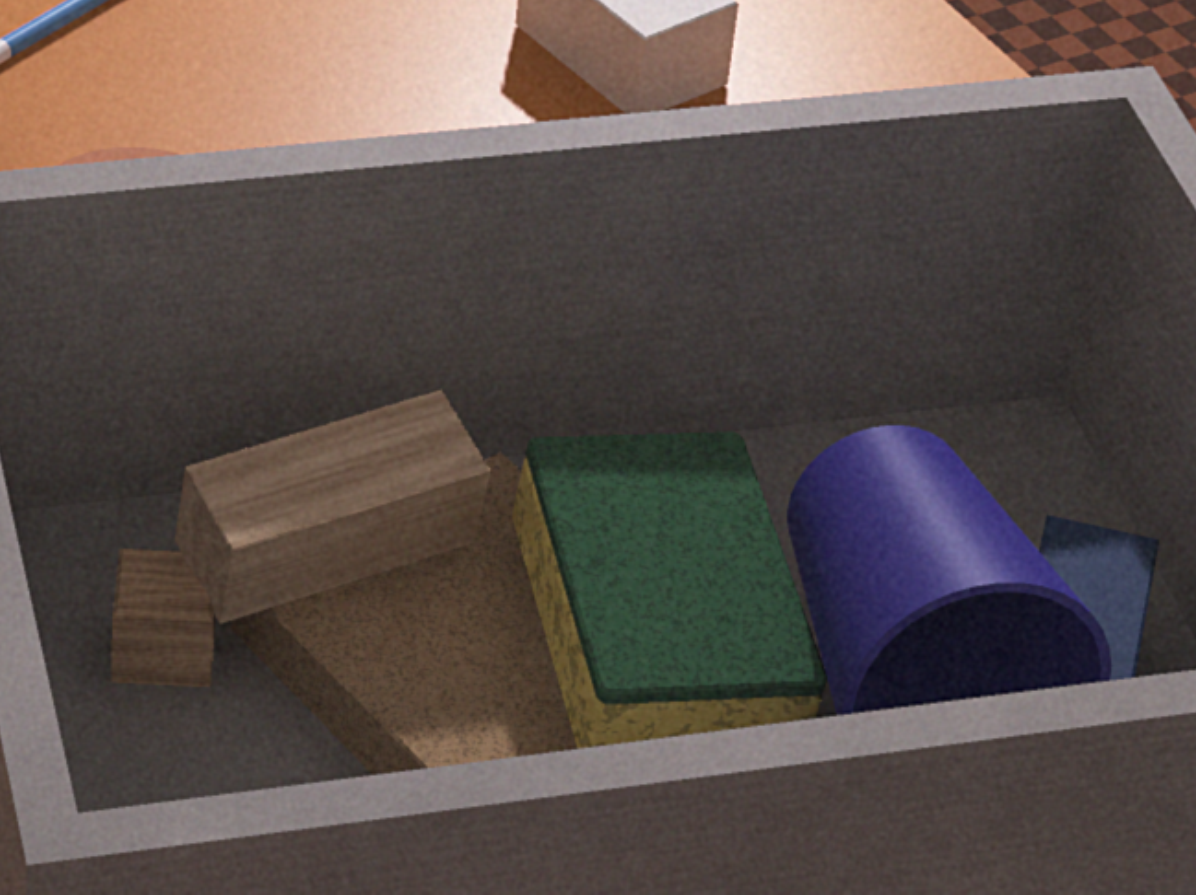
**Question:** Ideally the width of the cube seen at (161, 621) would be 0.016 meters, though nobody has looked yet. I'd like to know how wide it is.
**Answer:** 0.028 meters

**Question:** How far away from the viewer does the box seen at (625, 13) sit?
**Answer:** 1.321 meters

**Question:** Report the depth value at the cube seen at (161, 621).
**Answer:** 1.084 meters

